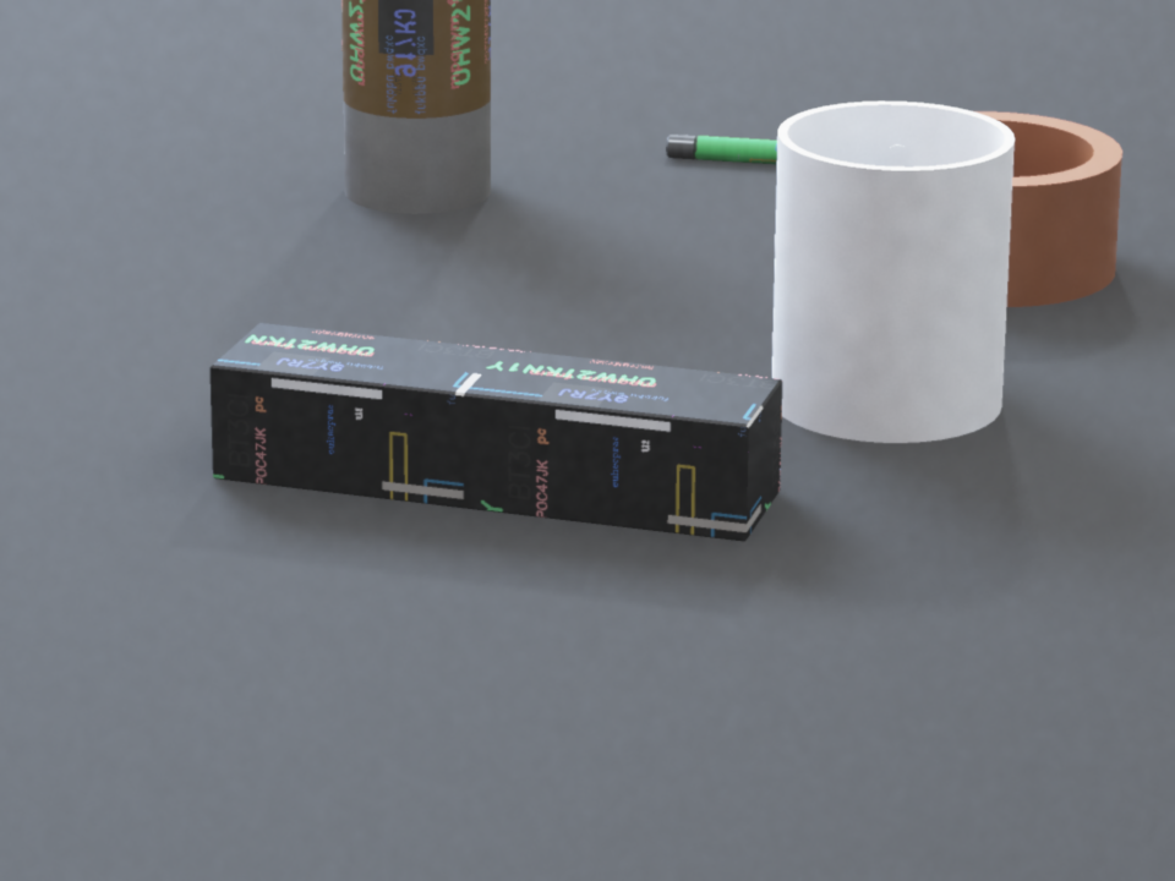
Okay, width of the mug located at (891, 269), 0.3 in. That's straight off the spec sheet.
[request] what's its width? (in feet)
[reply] That 0.3 in doesn't fit this picture. I'd estimate 0.3 feet.
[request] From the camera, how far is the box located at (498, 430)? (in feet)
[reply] 4.3 feet.
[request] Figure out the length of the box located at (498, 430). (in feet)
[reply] 0.6 feet.
